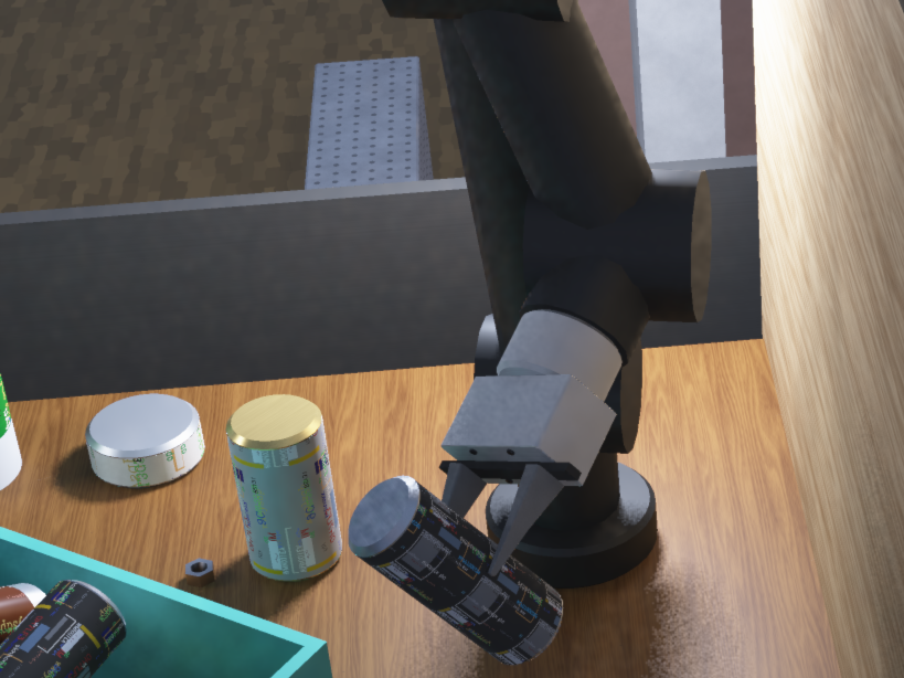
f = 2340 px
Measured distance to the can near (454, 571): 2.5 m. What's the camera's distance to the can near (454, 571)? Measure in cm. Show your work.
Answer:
Distance from the camera = 250.0 cm (your figure)
So the depth is 250.0 cm.
